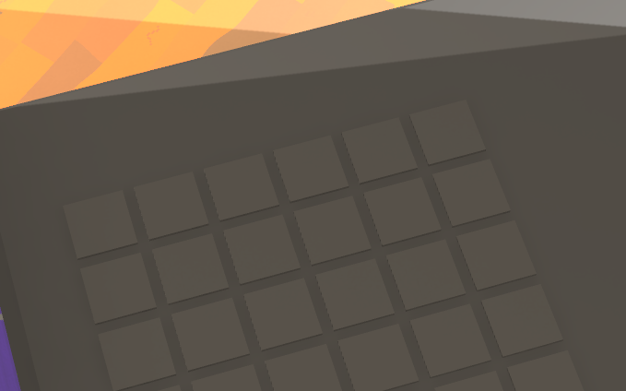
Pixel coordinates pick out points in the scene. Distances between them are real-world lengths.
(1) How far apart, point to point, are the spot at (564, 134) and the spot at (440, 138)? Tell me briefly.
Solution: Looks like 1.3 inches.
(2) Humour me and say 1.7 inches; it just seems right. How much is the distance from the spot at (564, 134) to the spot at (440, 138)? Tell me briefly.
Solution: I'd say 1.3 inches.
